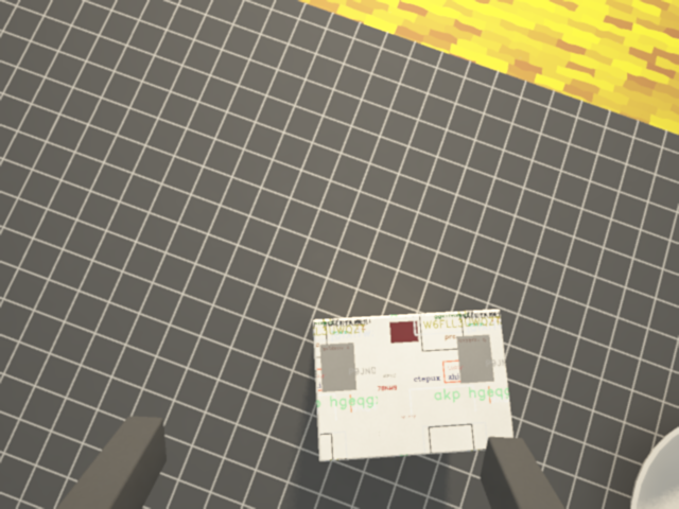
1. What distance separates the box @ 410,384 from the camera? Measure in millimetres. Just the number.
193
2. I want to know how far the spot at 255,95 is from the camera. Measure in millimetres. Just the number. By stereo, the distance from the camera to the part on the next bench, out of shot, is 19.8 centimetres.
316
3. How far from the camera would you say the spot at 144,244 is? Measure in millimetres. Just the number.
298
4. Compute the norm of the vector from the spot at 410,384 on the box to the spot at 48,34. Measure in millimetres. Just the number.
350
